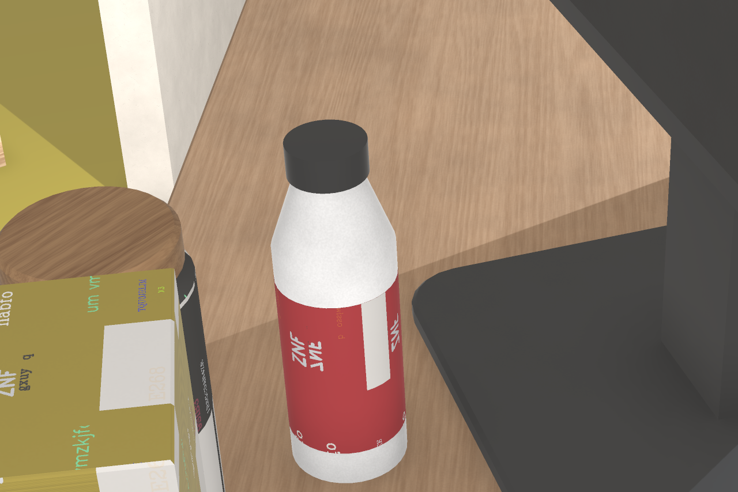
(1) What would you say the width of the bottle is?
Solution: 4.5 centimetres.
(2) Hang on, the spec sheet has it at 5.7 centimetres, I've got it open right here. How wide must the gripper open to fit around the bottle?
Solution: 5.7 centimetres.
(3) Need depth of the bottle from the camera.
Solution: 75.4 centimetres.
